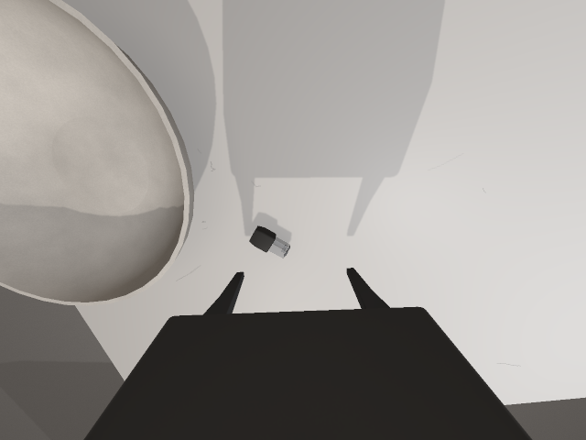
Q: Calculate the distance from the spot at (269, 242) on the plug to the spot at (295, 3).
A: roughly 6.3 inches
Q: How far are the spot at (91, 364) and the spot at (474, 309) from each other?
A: roughly 84.2 inches
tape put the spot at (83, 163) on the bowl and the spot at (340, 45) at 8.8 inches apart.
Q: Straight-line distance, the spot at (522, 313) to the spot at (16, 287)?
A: roughly 18.2 inches
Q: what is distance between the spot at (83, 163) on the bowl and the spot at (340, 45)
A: 8.8 inches
